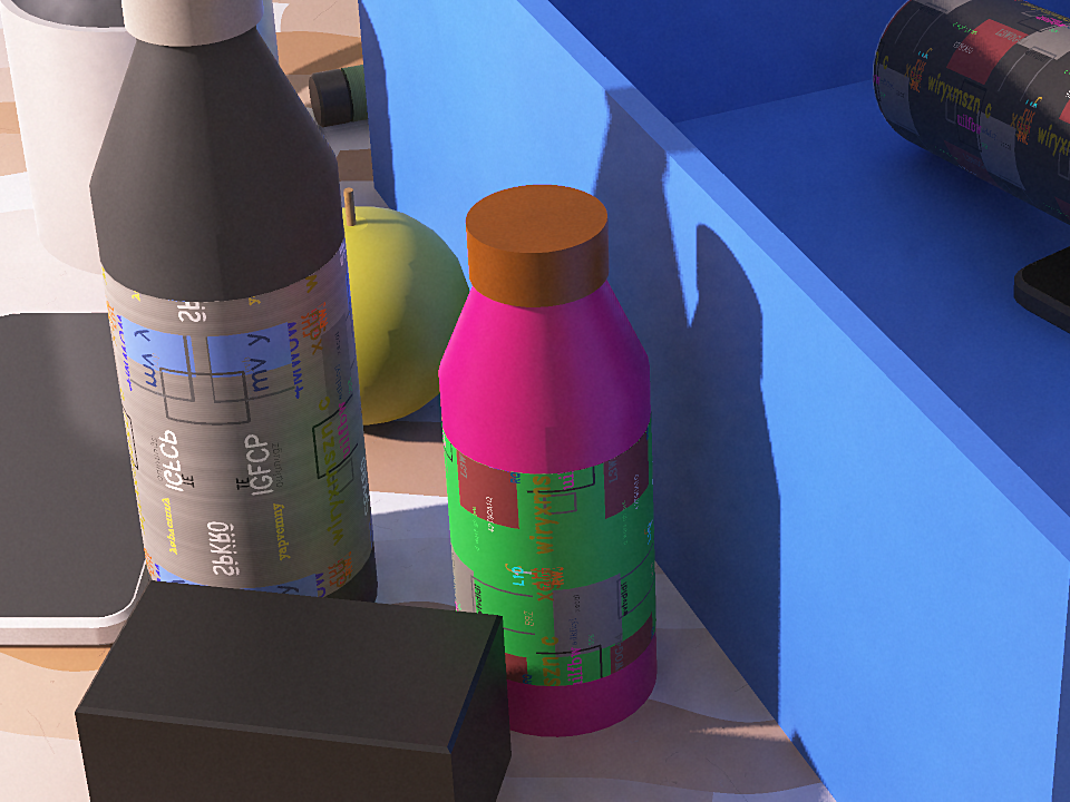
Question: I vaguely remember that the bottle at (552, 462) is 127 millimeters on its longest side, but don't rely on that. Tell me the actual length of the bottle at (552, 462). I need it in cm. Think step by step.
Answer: Distance from the camera ~ 58.0 cm
Edges: (531, 185), (568, 736)
Apparent size = sqrt((568 - 531)**2 + (736 - 185)**2) = 552 px
Focal length ~ 2620 px
Physical size = distance from the camera * apparent size / focal length = 58.0 * 552 / 2620 = 12.2 cm
